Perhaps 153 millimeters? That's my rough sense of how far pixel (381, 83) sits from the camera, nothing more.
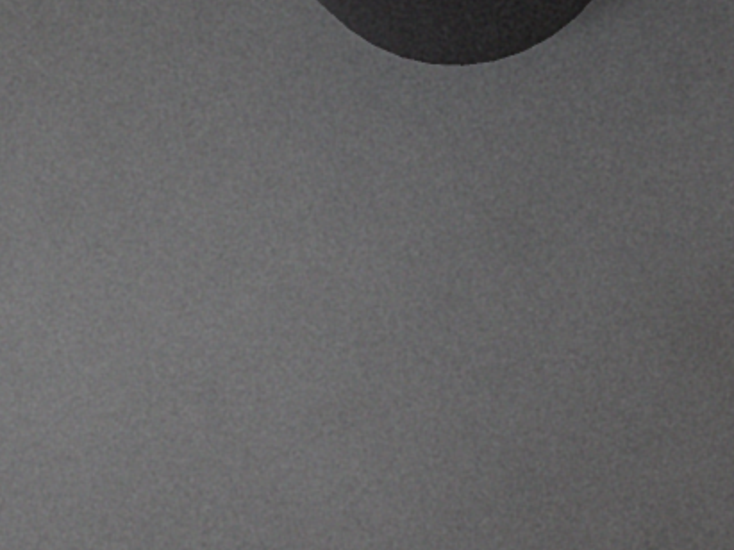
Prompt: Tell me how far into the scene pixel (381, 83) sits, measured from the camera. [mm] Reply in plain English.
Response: I'd estimate 187 millimeters.

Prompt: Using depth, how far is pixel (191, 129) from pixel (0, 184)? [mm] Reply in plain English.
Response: The distance is about 44 millimeters.

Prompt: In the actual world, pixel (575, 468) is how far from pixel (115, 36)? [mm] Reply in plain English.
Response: Estimated: 134 millimeters.

